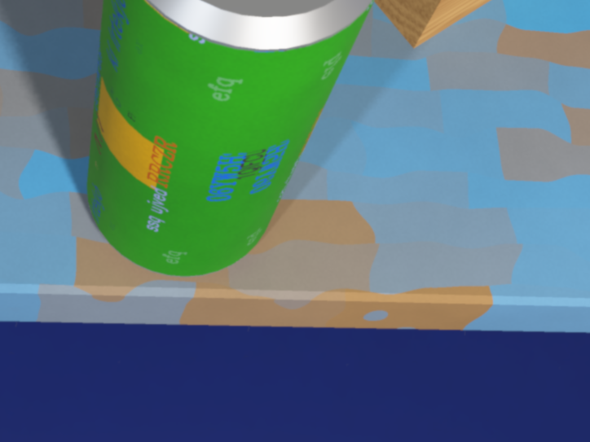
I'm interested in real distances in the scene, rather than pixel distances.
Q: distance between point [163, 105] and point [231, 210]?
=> around 5.2 cm
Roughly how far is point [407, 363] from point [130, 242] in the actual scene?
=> around 91.2 cm
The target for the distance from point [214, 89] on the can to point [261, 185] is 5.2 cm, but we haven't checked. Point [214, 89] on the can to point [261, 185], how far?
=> around 5.4 cm
